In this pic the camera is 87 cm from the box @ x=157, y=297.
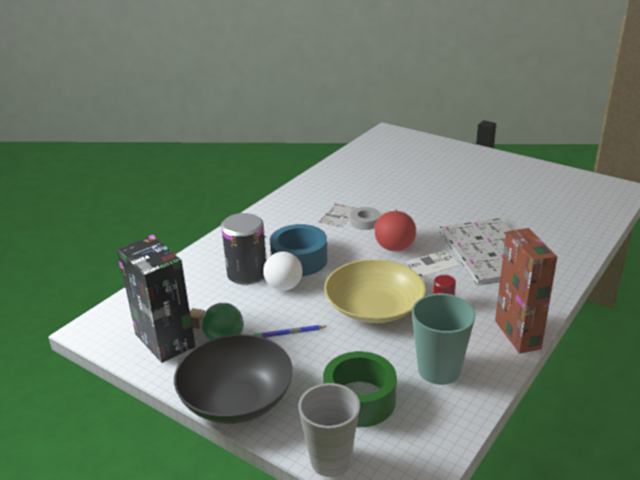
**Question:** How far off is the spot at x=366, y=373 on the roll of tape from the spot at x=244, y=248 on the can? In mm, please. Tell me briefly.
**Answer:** 268 mm

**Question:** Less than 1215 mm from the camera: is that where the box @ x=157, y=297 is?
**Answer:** Yes

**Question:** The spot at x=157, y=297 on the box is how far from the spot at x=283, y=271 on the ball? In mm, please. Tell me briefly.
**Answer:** I get 203 mm.

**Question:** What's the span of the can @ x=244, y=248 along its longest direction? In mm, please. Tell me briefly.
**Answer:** 105 mm.

